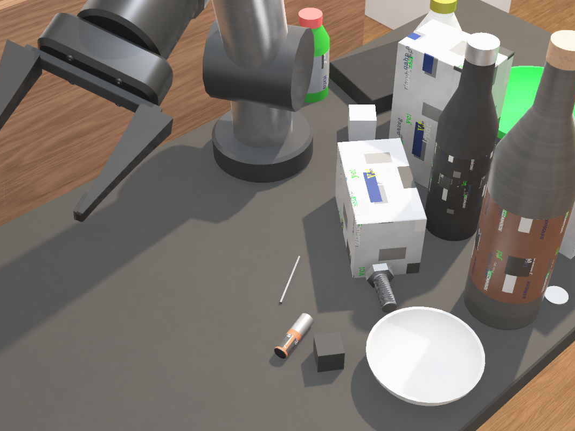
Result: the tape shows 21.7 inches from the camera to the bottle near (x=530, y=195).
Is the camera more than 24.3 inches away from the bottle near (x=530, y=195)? no
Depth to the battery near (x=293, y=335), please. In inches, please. 25
